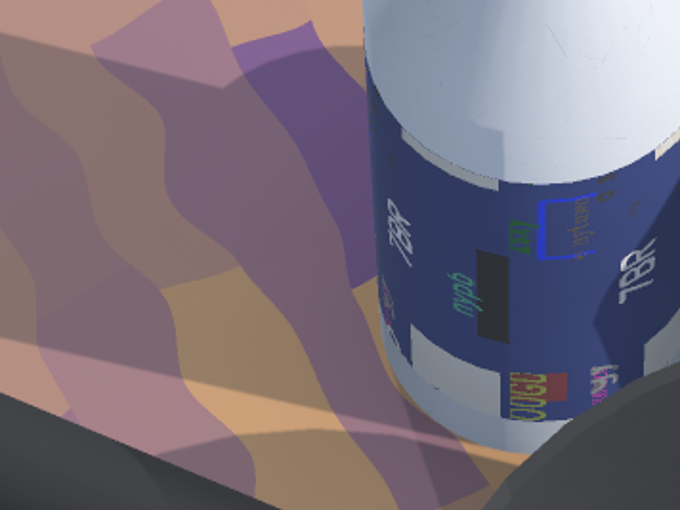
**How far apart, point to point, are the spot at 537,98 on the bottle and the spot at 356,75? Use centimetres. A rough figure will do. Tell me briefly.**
About 16 cm.

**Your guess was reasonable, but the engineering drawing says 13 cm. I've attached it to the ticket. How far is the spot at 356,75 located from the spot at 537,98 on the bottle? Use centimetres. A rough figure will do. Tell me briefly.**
It comes to 13 cm.

